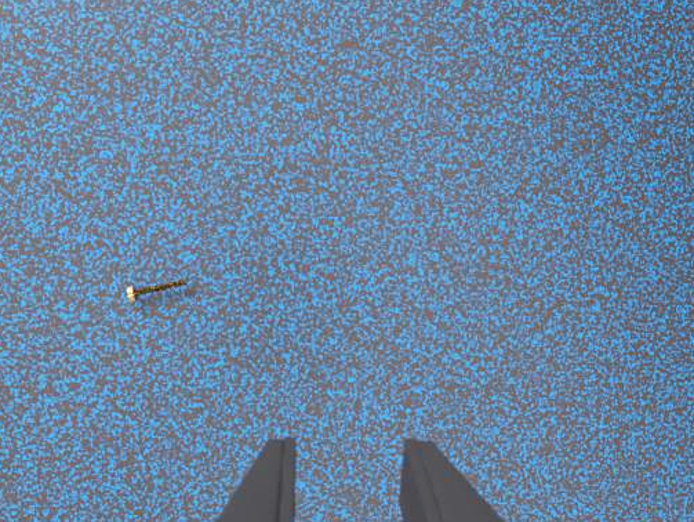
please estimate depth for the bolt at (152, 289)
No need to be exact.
~24 centimetres
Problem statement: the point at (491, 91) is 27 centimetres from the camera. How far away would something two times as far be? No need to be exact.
54 centimetres
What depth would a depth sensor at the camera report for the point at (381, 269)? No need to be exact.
~27 centimetres
